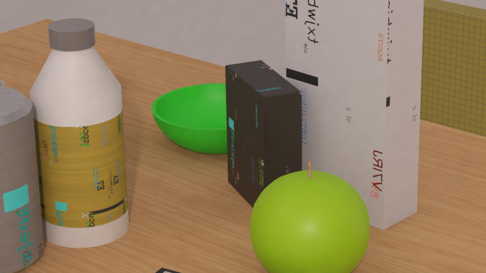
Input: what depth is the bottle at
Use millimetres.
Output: about 866 mm
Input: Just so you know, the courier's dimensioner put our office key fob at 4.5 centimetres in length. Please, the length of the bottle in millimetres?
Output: about 154 mm
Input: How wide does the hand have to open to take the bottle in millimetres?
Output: about 58 mm
